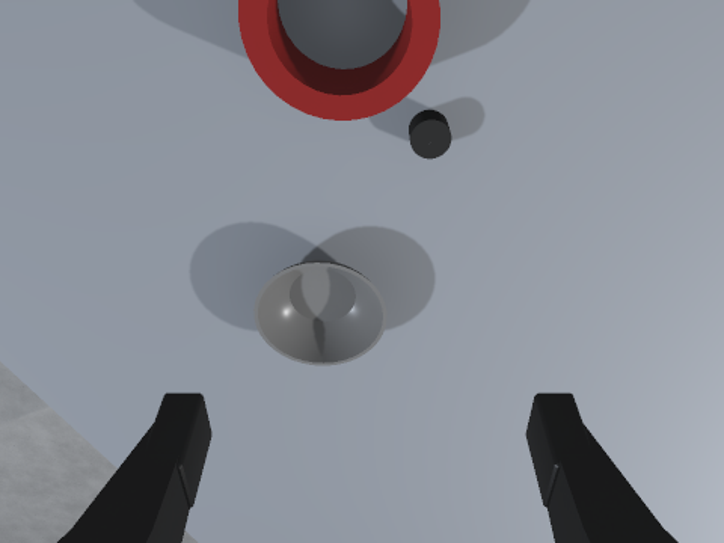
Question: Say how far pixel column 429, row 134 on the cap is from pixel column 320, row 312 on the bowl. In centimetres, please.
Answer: Roughly 17.5 cm.

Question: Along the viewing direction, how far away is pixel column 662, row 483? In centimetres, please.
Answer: Pixel column 662, row 483 sits about 62.4 cm away.

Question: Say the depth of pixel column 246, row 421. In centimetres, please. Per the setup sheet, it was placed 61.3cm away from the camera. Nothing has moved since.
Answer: That's 61.3 cm.

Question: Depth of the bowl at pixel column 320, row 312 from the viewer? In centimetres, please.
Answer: 52.7 cm.

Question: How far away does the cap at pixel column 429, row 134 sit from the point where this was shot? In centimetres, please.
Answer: 41.7 cm from the camera.

